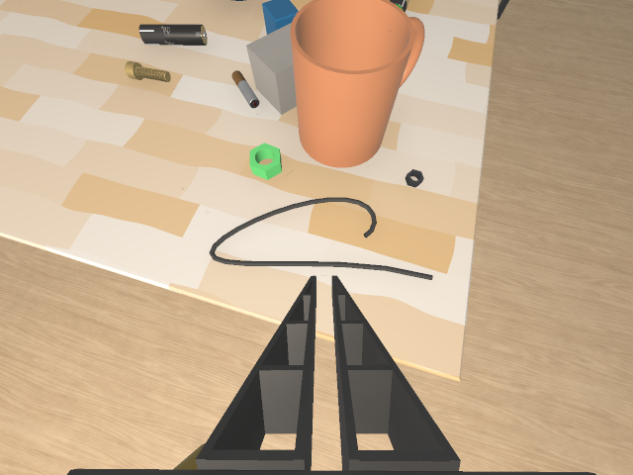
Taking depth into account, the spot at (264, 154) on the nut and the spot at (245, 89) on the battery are 77 mm apart.
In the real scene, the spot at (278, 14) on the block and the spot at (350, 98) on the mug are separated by 169 mm, point to point.
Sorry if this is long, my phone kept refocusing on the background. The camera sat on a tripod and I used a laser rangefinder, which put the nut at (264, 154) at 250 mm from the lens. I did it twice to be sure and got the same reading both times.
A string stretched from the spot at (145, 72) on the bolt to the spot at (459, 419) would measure 1280 mm.
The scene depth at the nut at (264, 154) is 250 mm.
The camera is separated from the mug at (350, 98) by 181 mm.
